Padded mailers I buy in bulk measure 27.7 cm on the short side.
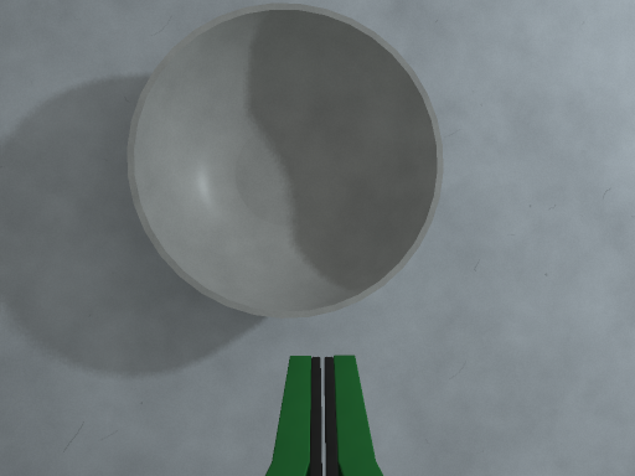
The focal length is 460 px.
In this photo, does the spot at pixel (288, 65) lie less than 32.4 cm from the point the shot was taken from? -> yes
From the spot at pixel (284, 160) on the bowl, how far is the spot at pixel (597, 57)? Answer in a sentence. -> That's roughly 19.8 cm.
